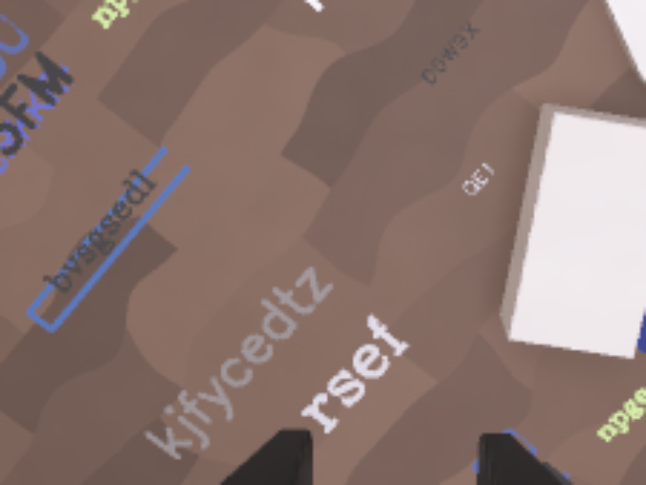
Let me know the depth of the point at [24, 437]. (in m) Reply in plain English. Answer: I'd estimate 0.509 meters.
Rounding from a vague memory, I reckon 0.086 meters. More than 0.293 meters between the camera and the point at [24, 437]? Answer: yes
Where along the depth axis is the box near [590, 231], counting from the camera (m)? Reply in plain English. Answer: 0.425 meters from the camera.
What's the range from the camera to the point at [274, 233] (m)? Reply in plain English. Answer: I'd estimate 0.472 meters.
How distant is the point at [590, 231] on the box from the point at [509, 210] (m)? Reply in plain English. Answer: Around 0.048 meters, point to point.
